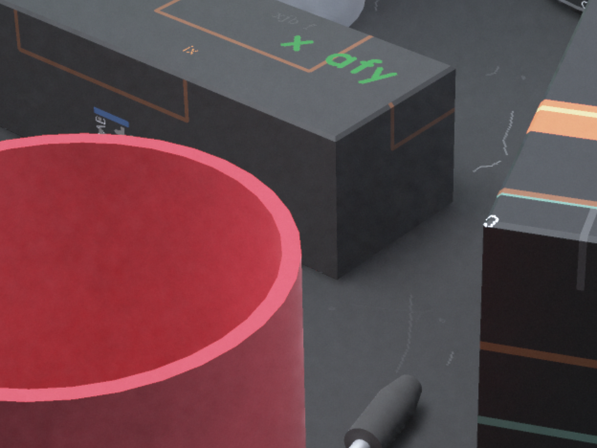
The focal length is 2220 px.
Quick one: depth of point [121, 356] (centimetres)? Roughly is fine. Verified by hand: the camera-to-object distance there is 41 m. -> 41 m can't be right. It looks like about 41 cm.
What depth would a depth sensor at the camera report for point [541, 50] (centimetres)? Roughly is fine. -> 60 cm
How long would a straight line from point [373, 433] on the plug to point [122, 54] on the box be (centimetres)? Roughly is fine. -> 12 cm
